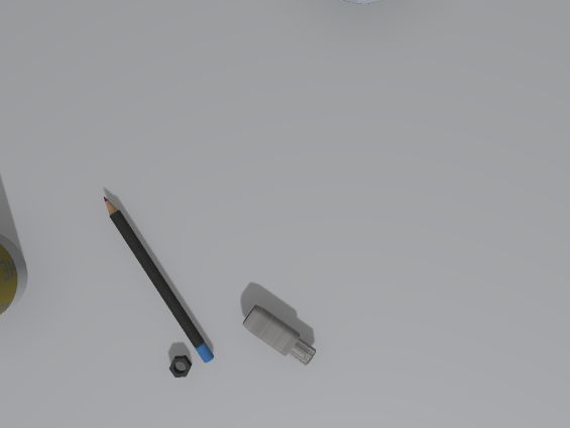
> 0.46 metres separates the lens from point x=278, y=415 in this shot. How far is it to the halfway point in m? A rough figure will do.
0.23
